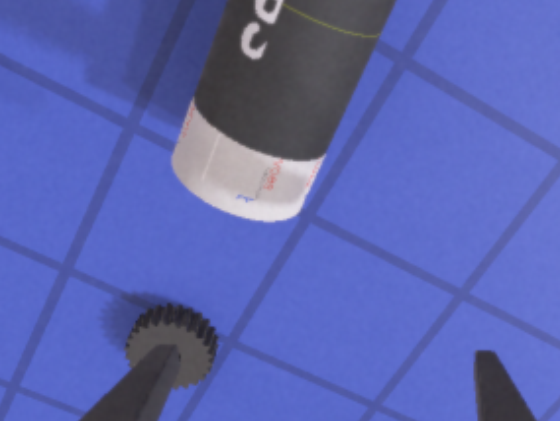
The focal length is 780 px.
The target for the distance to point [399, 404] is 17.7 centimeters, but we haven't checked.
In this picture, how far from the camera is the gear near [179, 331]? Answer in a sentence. The gear near [179, 331] sits 23.1 centimeters from the camera.
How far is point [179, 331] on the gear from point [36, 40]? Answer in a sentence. Point [179, 331] on the gear and point [36, 40] are 8.5 centimeters apart.
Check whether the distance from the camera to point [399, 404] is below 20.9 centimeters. No
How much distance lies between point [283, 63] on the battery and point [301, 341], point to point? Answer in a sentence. Measured point to point, point [283, 63] on the battery and point [301, 341] are 10.2 centimeters apart.
